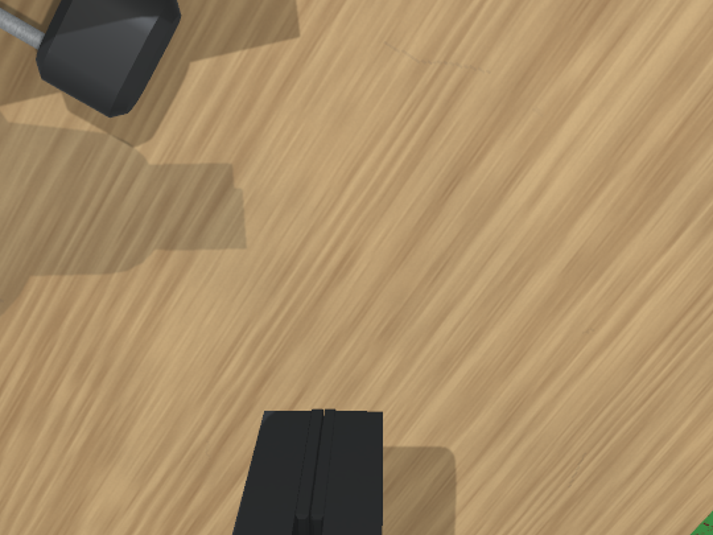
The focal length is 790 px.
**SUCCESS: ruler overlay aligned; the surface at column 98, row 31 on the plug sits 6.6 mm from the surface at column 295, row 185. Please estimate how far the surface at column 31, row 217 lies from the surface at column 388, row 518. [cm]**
15 cm

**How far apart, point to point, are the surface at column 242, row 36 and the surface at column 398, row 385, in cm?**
11.5 cm

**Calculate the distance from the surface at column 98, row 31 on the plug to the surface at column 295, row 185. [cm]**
About 6.6 cm, going by the photo. Is 6.6 mm a typo?

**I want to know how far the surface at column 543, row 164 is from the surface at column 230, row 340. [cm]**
10.7 cm

